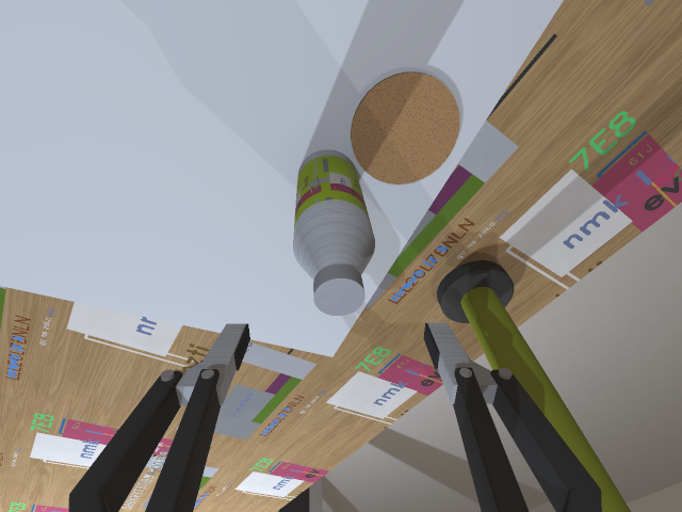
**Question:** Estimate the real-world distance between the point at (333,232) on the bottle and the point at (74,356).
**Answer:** 45.2 centimetres

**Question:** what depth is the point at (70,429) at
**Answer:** 56 centimetres

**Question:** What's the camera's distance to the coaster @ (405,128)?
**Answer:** 30.6 centimetres

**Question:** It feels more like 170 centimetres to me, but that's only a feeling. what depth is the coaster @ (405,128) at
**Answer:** 30.6 centimetres

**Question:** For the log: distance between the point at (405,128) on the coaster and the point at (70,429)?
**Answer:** 68.6 centimetres

